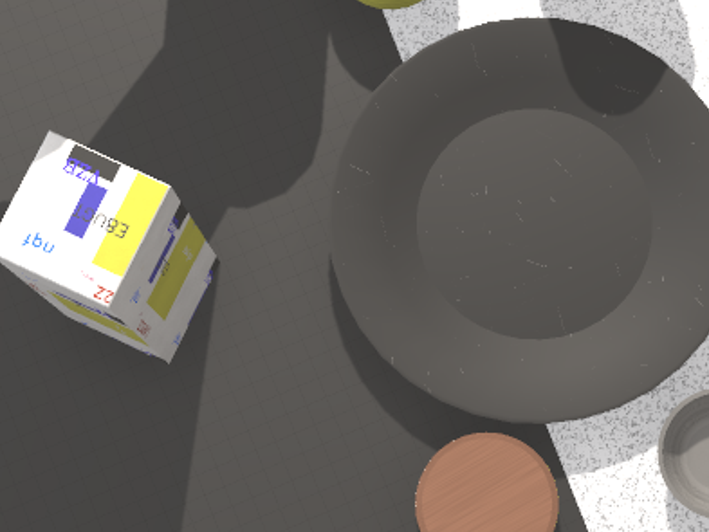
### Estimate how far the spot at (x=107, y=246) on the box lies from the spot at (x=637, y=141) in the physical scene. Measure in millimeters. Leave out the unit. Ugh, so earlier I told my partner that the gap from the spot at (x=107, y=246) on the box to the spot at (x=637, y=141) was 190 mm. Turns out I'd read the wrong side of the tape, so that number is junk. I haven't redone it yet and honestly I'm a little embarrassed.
372

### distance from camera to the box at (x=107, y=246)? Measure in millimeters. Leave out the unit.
1014

